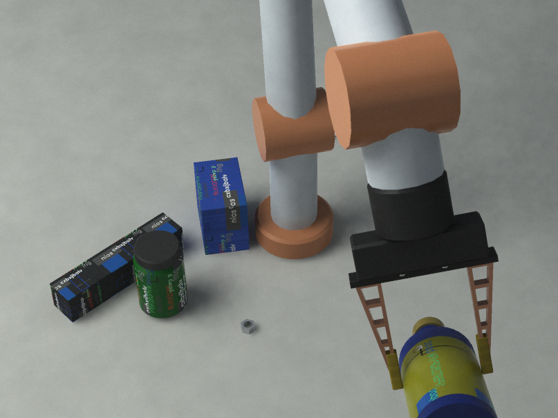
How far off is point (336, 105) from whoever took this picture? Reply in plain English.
964 mm, roughly.
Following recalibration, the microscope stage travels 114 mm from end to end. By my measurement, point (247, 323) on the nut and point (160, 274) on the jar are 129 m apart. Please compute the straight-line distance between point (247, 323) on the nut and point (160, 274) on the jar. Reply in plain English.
That 129 m doesn't fit this picture. I'd estimate 129 mm.
